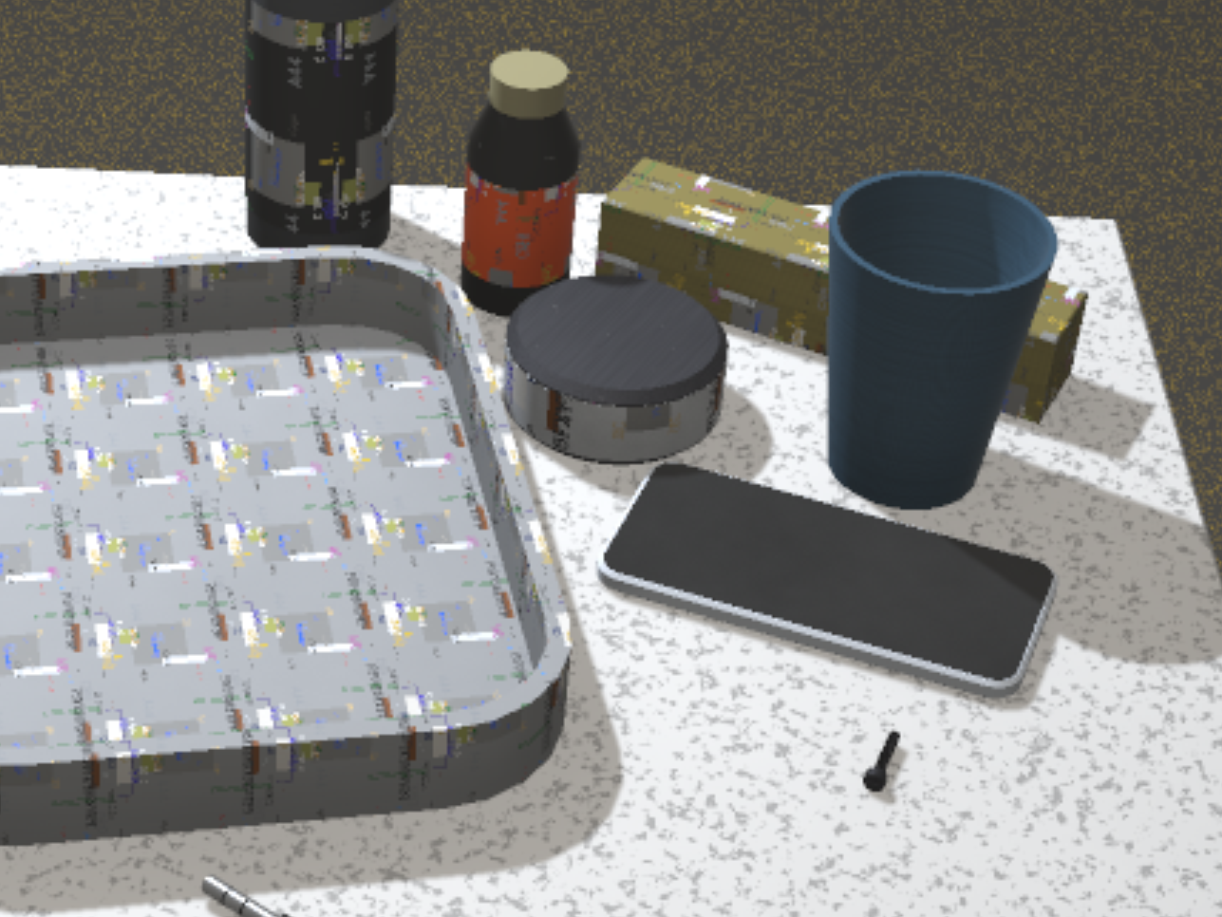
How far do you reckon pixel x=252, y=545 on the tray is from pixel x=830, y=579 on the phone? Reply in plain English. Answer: 20.7cm or so.
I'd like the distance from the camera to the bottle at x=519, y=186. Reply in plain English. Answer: Looks like 113.1cm.
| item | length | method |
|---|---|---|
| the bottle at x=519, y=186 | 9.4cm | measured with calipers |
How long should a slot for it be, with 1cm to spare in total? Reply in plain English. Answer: That comes to 10.4cm.
